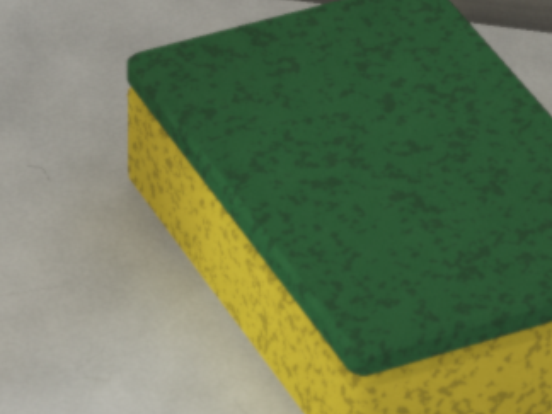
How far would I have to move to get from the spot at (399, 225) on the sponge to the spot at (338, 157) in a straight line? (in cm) 2.3 cm
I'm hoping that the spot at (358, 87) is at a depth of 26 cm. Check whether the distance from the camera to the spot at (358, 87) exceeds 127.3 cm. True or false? False
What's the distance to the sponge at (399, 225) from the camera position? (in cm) 80.8 cm
